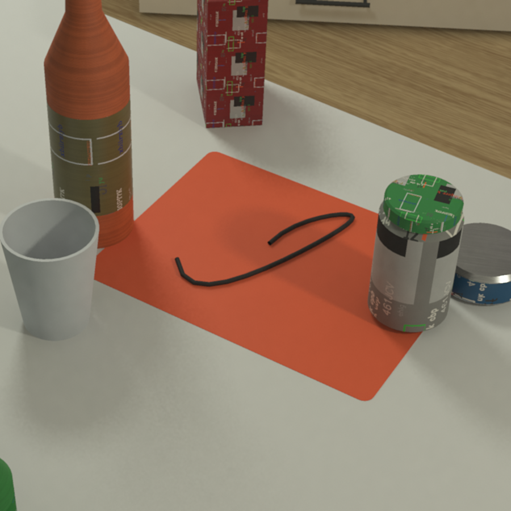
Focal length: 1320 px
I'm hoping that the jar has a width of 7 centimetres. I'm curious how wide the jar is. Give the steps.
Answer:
Distance from the camera ≈ 113.6 cm
Opposite edges: (374, 248), (457, 258)
Size in pixels = sqrt((457 - 374)^2 + (258 - 248)^2) = 84 px
Actual size = distance from the camera * size in pixels / focal length = 113.6 * 84 / 1320 = 7.2 cm
